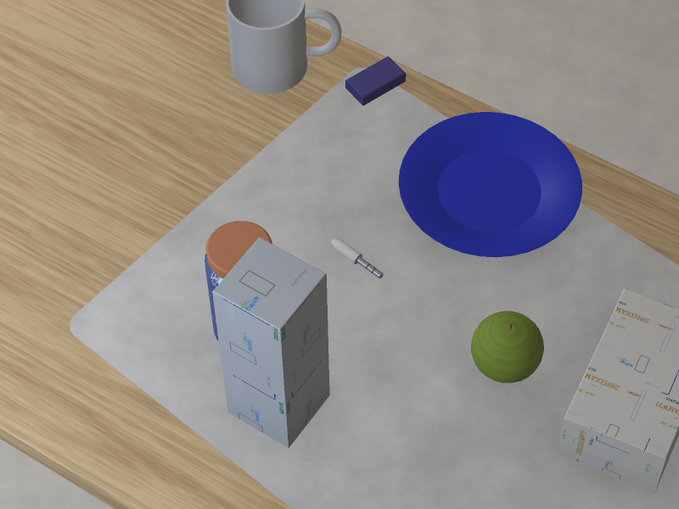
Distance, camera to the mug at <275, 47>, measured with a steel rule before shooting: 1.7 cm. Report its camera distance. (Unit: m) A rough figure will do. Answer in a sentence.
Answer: That 1.7 cm doesn't fit this picture. I'd estimate 1.7 meters.
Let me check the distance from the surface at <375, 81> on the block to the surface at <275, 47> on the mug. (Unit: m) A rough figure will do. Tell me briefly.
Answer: 0.1 meters
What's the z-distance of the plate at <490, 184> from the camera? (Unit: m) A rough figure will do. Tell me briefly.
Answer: 1.6 meters or so.
